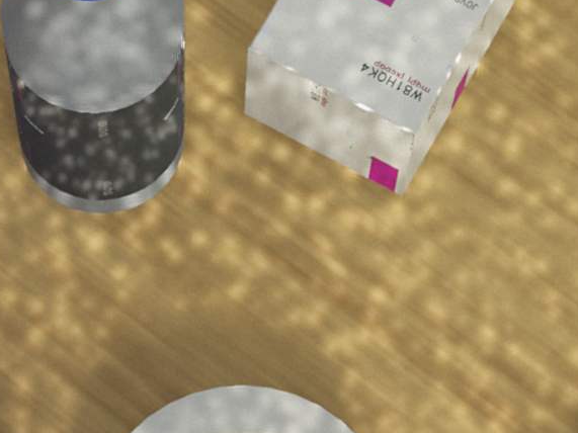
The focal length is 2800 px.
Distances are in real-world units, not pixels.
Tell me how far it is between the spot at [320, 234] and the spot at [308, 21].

8.9 cm

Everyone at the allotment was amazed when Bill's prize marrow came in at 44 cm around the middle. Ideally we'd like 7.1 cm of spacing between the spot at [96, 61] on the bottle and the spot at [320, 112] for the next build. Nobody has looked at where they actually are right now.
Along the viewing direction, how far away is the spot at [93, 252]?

106.9 cm

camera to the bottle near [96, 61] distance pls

95.1 cm

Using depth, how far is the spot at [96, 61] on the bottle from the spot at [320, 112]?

12.5 cm

